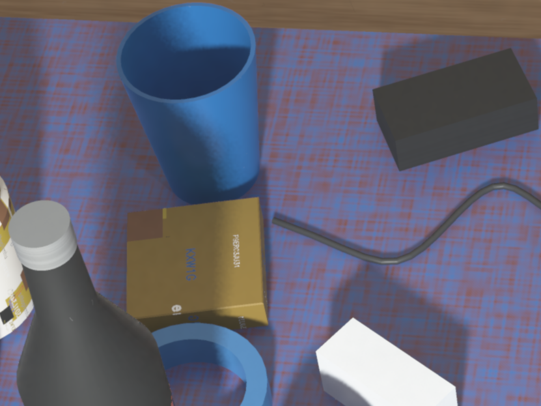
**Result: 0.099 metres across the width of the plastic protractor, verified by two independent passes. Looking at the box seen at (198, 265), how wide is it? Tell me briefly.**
Somewhere near 0.09 metres.

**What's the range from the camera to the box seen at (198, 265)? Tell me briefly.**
Around 1.35 metres.

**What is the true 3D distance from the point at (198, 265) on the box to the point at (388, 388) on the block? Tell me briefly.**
Roughly 0.17 metres.

